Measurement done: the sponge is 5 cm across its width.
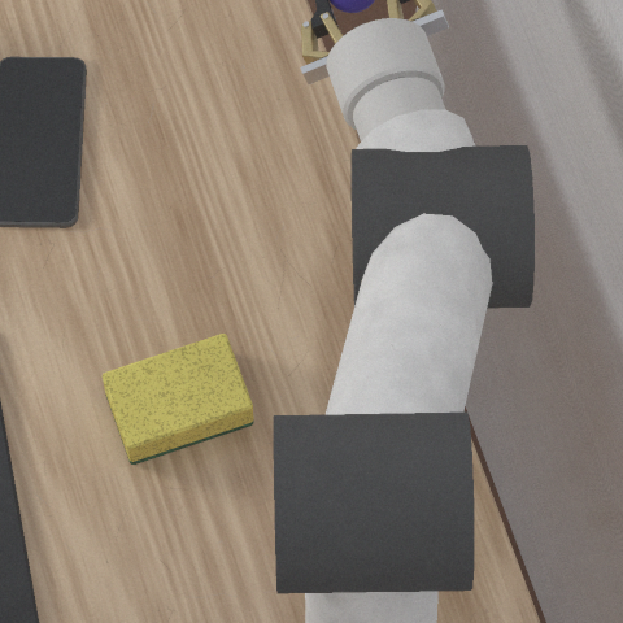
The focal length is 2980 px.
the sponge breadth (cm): 5
